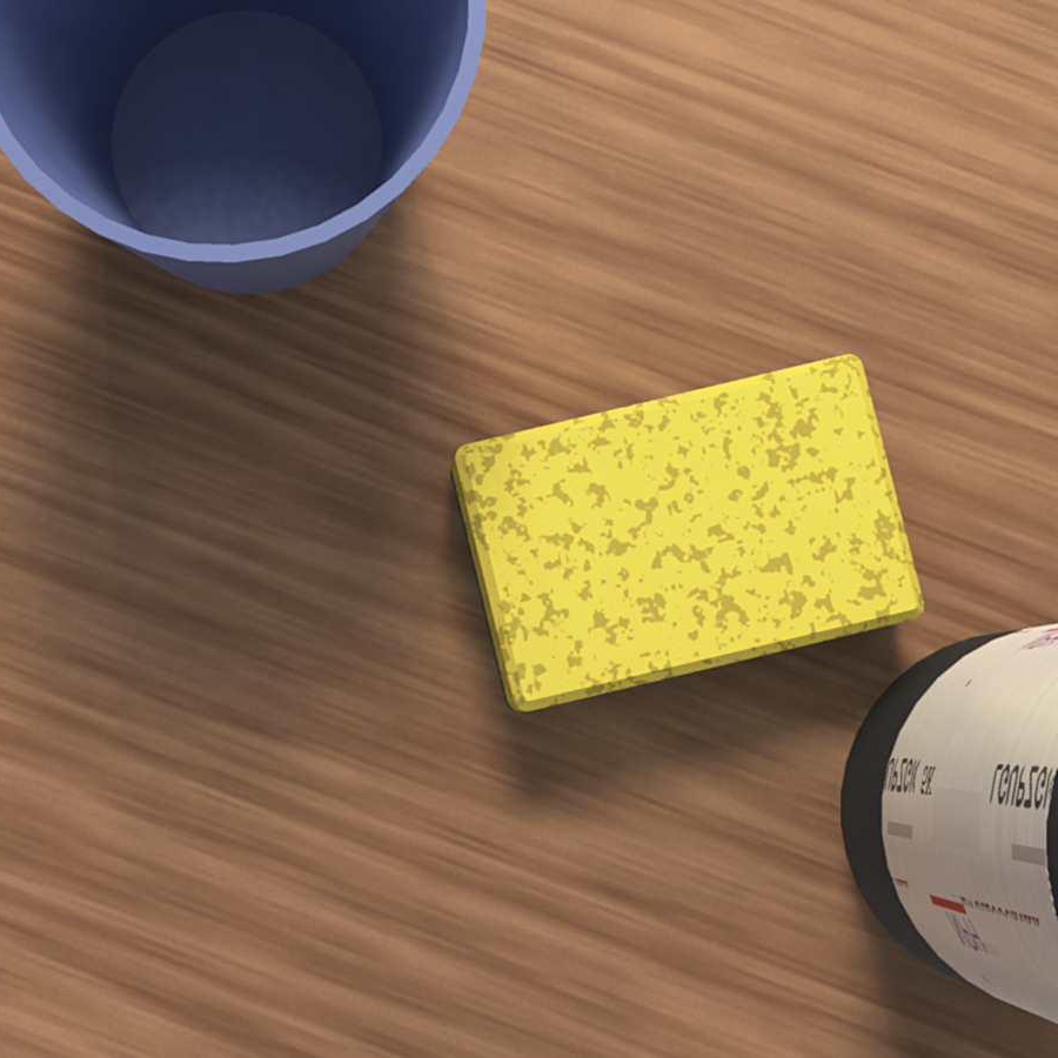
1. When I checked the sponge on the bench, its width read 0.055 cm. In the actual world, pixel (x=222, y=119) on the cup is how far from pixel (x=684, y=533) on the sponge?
Roughly 0.134 m
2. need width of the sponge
Roughly 0.055 m. The 0.055 cm figure must have the wrong number or unit.
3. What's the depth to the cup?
Roughly 0.513 m
